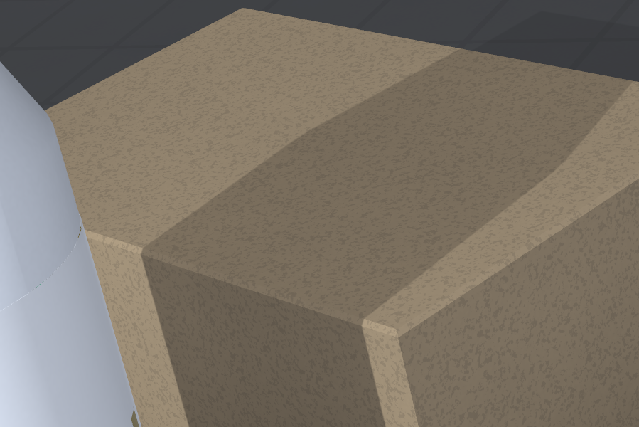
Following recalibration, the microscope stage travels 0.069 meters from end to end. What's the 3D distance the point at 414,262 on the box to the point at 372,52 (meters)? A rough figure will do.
Straight line: 0.09 meters.
